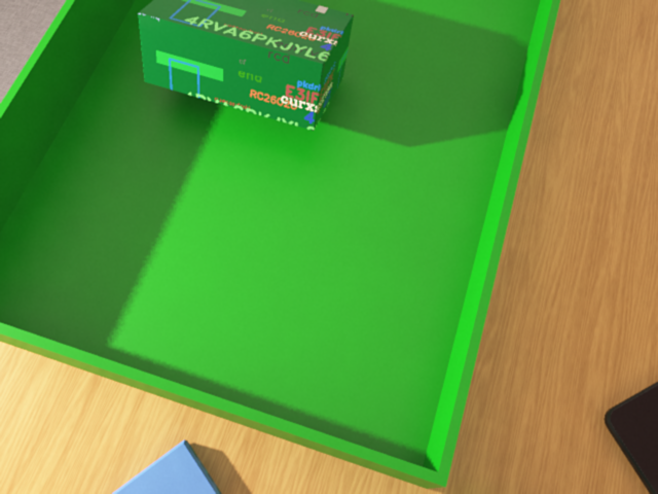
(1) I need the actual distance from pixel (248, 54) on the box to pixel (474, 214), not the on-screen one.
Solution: About 0.231 m, straight-line.
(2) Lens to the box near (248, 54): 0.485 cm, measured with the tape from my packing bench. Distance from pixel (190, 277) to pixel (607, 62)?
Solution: 0.446 m or so.
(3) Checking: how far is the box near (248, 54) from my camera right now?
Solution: 0.485 cm can't be right. It looks like about 0.485 m.
